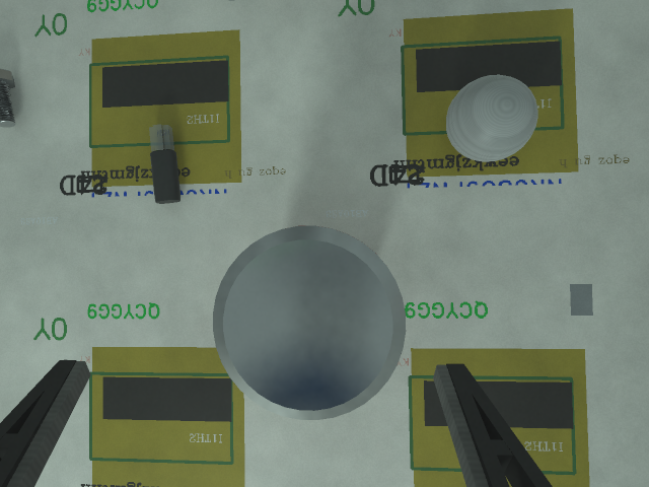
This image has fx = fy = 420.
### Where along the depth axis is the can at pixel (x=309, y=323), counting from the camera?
Roughly 4.4 inches.

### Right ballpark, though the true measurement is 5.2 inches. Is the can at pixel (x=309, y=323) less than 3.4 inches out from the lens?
no

